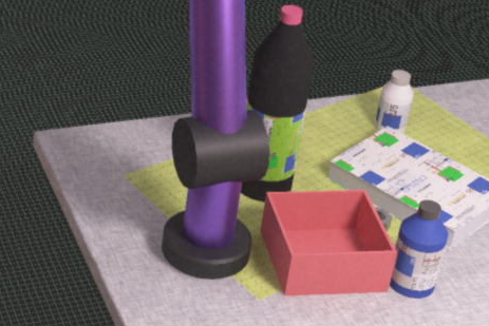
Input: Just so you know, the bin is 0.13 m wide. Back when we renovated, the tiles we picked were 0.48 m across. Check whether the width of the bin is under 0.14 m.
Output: Yes.
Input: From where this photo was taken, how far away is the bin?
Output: 1.48 m.
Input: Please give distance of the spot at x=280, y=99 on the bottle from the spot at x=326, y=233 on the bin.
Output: 0.16 m.
